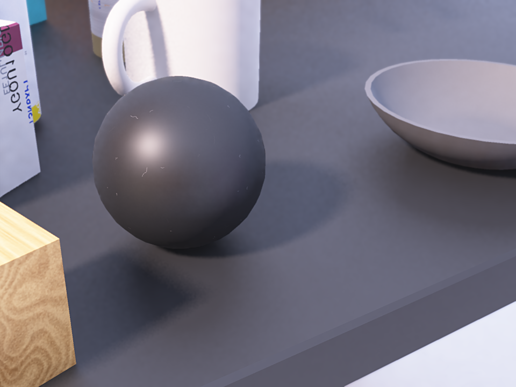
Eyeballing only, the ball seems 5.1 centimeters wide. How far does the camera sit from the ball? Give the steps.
Real size ≈ 6.4 cm
Edges: (92, 162), (265, 162)
Size in pixels = 265 − 92 = 173 px
Focal length ≈ 690 px
Distance from the camera = focal length × real size ÷ size in pixels = 690 × 6.4 ÷ 173 = 25.5 cm
